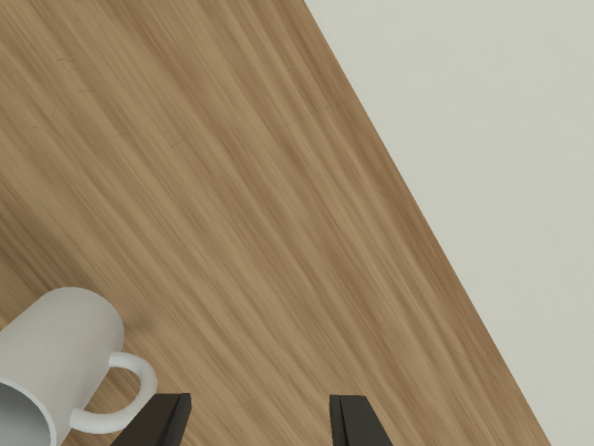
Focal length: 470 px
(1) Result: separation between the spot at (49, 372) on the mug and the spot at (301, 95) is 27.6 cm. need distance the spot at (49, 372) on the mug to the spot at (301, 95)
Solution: 27.6 cm
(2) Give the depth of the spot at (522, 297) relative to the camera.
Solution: 43 cm
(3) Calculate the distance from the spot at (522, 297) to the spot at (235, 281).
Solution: 26.3 cm
